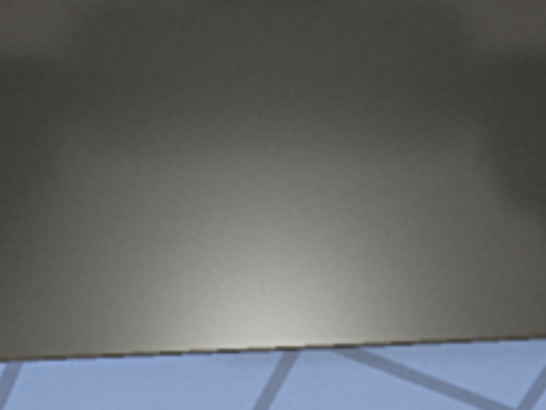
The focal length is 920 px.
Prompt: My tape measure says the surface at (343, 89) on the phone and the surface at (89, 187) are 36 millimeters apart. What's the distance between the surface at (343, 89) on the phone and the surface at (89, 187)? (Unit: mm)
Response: 36 millimeters

